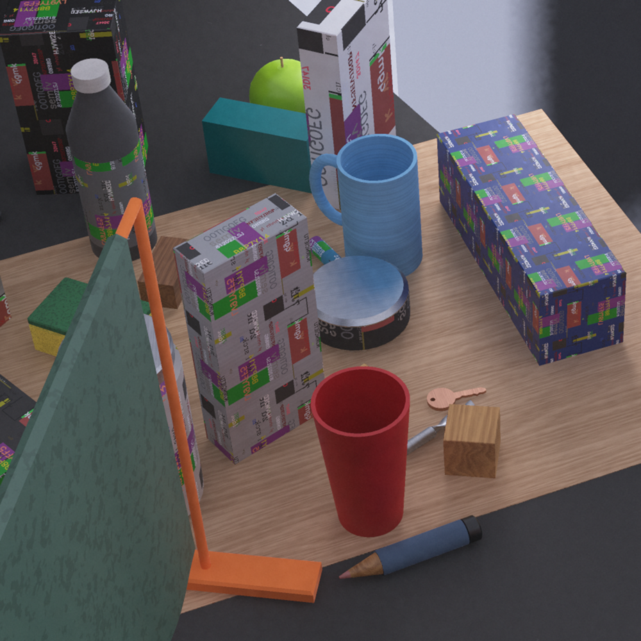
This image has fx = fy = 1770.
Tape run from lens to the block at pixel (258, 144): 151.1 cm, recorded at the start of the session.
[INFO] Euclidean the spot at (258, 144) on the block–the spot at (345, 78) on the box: 12.8 cm.
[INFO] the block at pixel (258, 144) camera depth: 151.1 cm.
